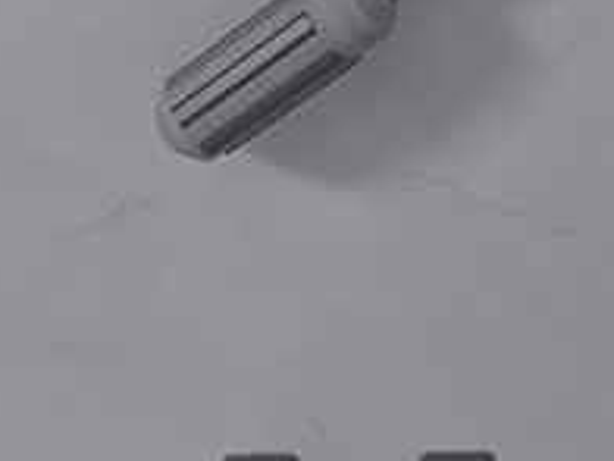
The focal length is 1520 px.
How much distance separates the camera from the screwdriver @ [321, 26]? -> 212 mm.
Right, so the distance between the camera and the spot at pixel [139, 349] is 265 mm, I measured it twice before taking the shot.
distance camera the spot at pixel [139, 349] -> 265 mm.
